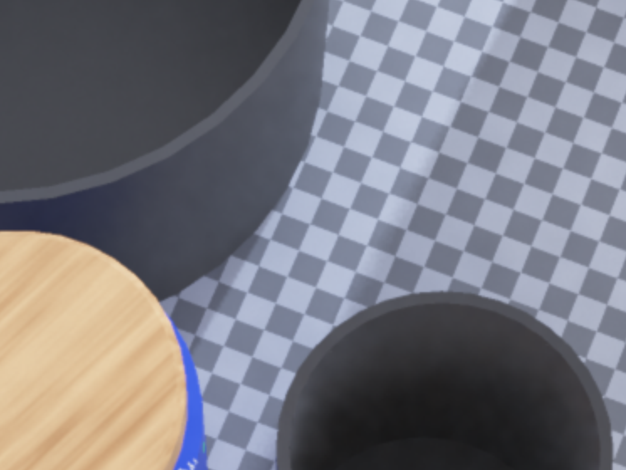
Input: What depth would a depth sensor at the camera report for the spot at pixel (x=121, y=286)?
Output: 648 mm
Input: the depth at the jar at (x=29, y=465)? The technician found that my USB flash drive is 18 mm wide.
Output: 632 mm
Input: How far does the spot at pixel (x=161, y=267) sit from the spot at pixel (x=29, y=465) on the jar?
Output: 140 mm
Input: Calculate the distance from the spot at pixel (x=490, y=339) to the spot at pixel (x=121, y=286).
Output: 98 mm
